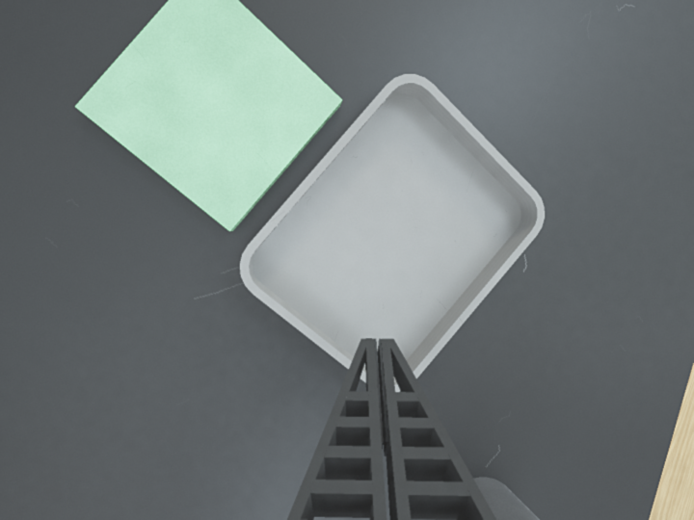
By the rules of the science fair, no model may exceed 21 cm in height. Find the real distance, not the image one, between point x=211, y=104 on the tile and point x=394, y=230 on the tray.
10.3 cm

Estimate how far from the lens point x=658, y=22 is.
19.2 cm

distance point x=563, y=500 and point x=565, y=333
10.5 cm

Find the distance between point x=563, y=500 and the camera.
21.3 cm

